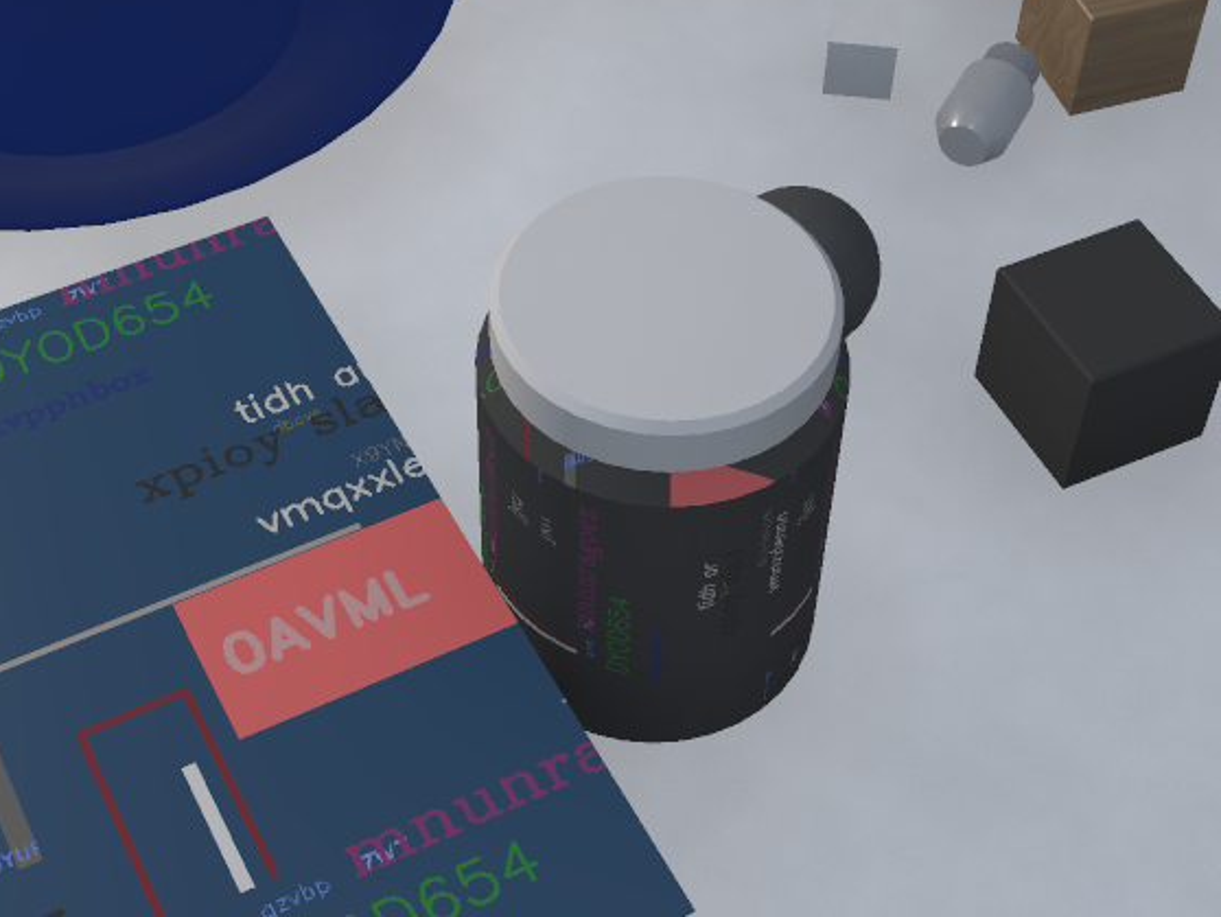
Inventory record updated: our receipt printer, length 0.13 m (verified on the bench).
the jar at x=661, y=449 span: 0.13 m.
